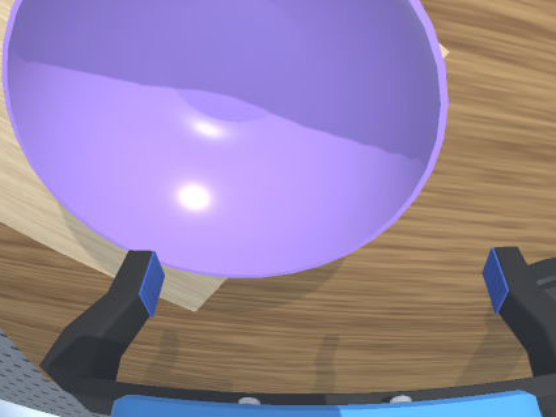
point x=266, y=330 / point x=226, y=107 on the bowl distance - 10.1 inches
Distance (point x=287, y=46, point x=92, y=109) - 4.3 inches
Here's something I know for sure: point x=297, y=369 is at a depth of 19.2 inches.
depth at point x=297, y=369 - 19.2 inches
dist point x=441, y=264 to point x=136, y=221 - 9.4 inches
